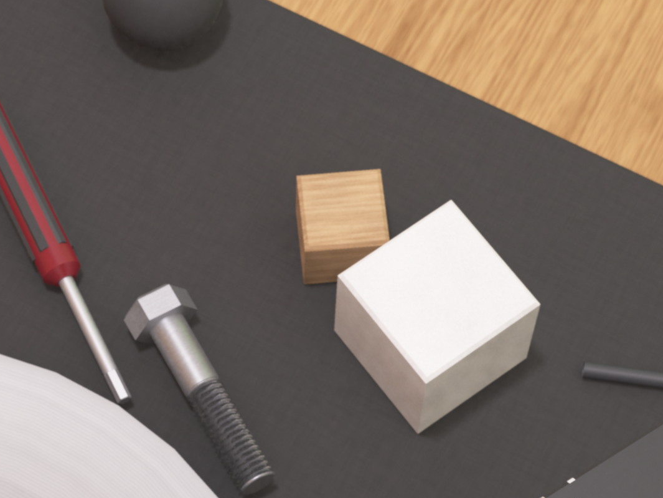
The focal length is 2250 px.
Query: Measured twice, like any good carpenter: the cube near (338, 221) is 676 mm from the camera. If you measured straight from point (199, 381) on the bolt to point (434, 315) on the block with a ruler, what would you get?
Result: 74 mm
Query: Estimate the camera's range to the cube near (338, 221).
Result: 676 mm
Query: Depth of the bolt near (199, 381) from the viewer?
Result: 664 mm
